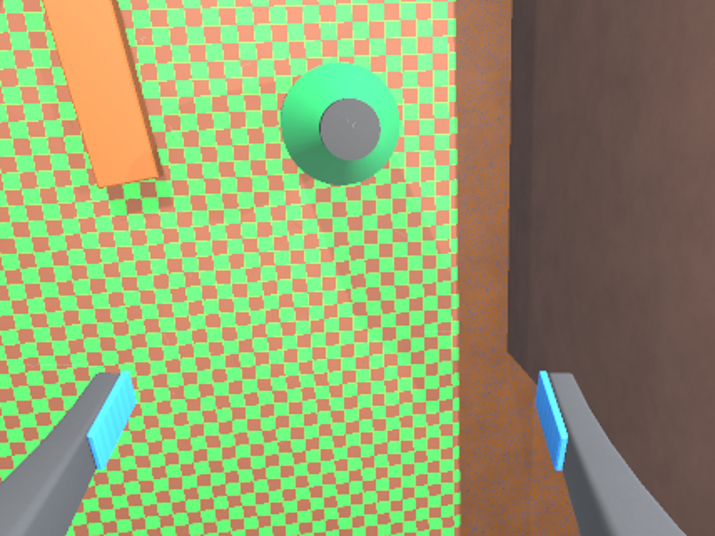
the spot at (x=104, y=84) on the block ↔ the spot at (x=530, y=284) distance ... 32.4 in.
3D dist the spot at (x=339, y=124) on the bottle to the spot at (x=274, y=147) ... 7.7 in.
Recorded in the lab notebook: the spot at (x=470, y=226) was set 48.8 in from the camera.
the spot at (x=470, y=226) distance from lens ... 48.8 in.
